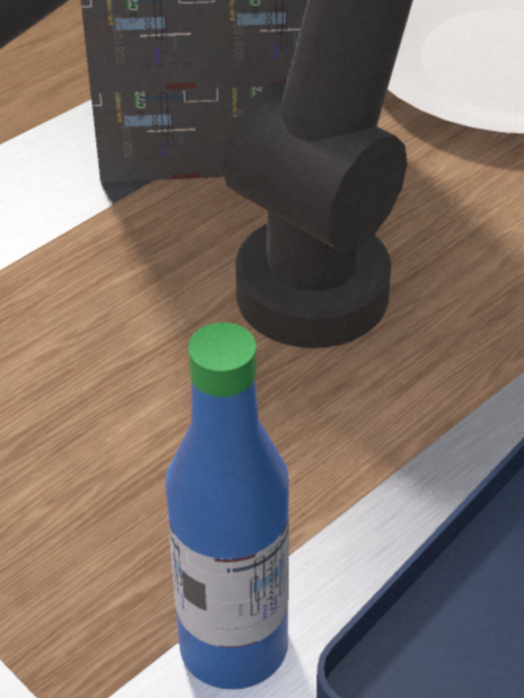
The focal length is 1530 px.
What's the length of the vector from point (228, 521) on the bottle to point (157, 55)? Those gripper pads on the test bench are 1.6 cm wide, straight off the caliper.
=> Between point (228, 521) on the bottle and point (157, 55), the distance is 43 cm.
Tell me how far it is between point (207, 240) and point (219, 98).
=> Straight-line distance, point (207, 240) to point (219, 98): 10.1 cm.
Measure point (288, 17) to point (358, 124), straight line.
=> As the crow flies, point (288, 17) to point (358, 124) is 15.3 cm.
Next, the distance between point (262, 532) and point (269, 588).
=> As the crow flies, point (262, 532) to point (269, 588) is 4.8 cm.
